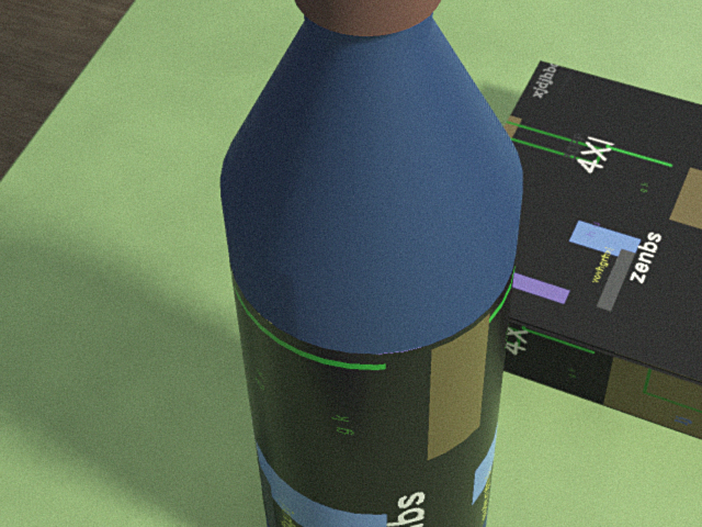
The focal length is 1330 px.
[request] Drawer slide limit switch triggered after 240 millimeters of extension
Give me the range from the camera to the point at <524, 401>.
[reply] Approximately 445 millimeters
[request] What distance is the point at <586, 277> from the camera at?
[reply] Approximately 442 millimeters
